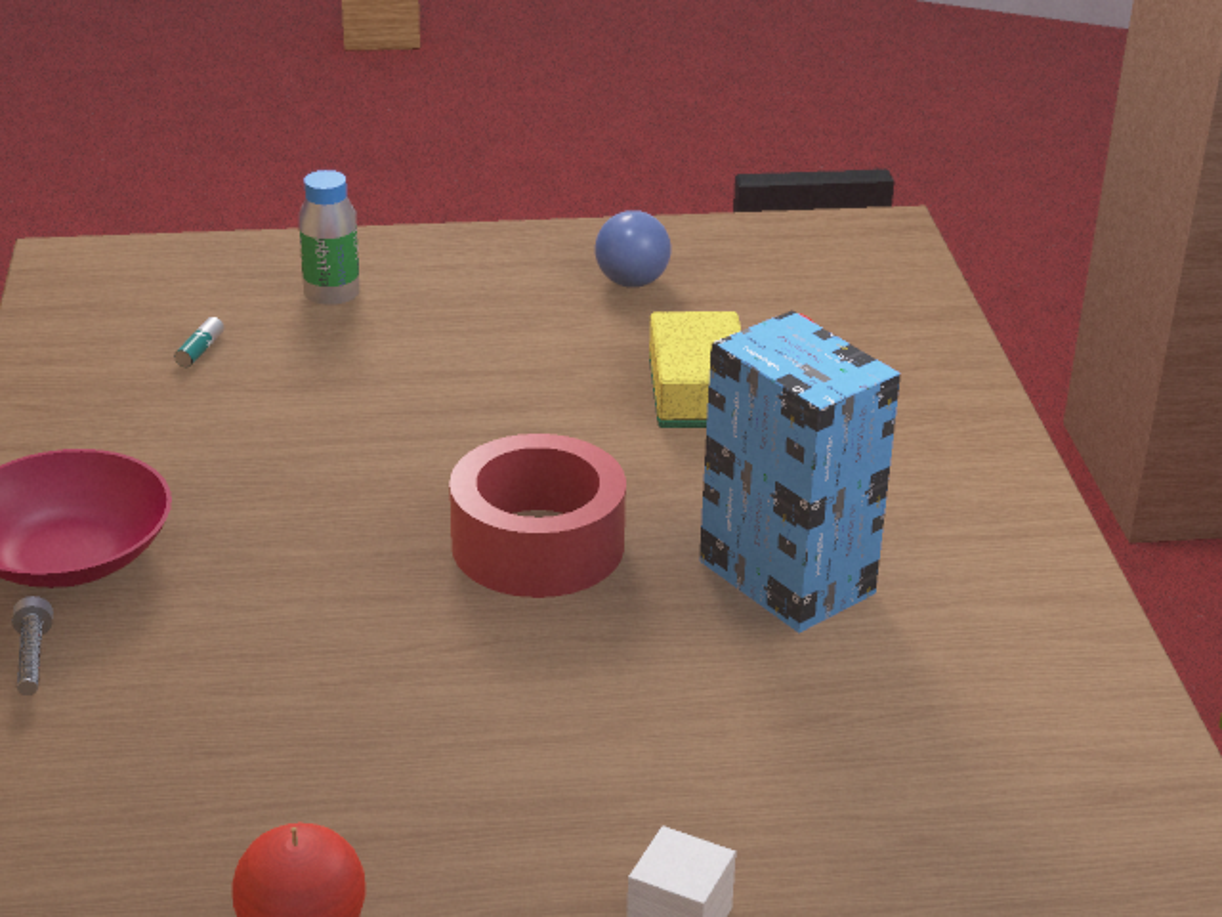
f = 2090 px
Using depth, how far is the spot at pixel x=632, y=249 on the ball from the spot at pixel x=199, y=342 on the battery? 32.3 centimetres
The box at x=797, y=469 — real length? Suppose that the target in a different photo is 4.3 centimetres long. 17.7 centimetres
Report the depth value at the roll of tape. 124.3 centimetres
